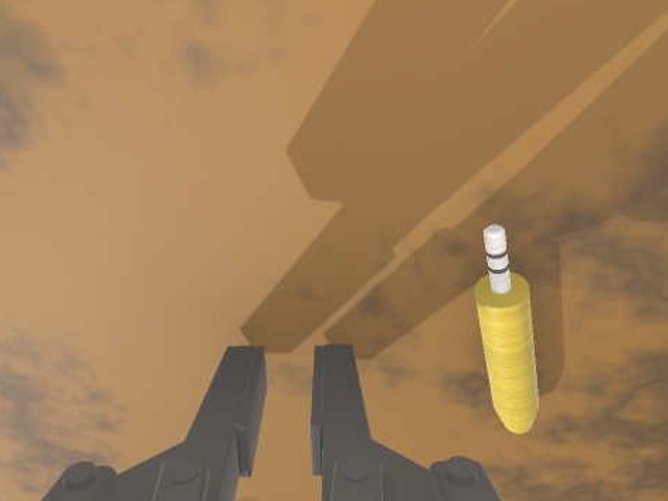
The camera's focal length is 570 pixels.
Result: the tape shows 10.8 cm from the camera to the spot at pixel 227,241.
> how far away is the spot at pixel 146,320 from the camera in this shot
12.3 cm
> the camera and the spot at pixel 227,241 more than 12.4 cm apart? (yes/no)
no
